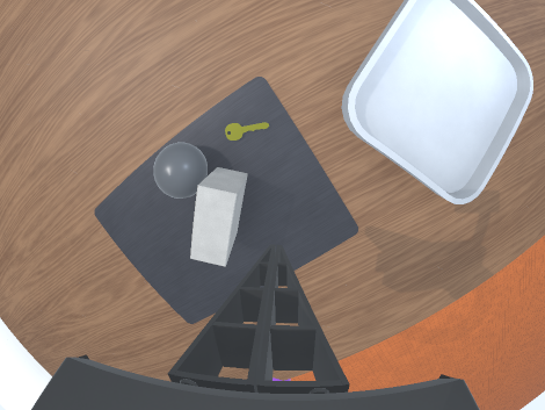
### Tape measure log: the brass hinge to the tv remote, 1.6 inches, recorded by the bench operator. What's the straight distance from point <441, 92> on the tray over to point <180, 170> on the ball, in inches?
11.6 inches

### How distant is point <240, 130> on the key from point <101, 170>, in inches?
7.4 inches

